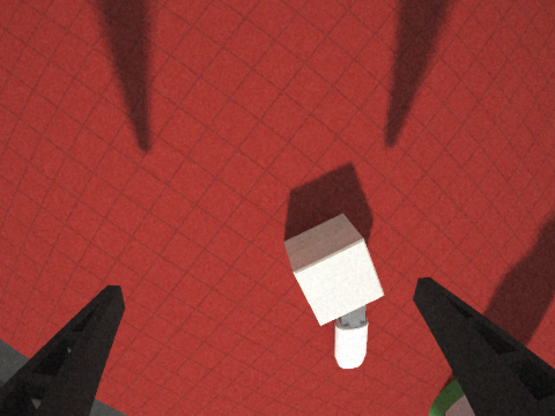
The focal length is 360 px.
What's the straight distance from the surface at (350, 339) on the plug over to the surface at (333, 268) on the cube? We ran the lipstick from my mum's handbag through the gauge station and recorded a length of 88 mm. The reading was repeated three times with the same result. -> 53 mm
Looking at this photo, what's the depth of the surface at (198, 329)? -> 168 mm
